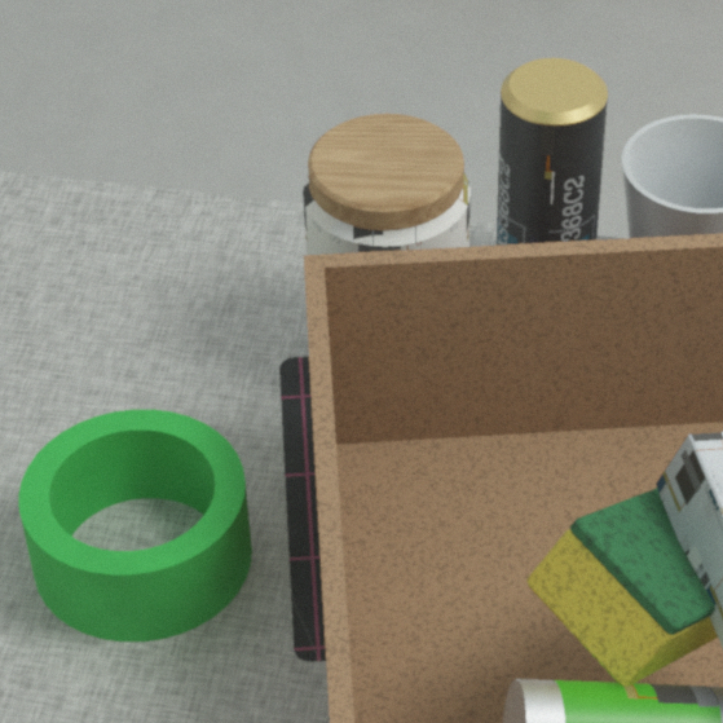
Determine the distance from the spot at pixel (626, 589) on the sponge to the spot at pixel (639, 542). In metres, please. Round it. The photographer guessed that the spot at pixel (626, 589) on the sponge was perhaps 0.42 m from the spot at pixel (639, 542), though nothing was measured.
0.03 m
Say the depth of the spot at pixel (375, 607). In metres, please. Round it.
0.95 m
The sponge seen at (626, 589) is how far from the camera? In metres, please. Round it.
0.79 m
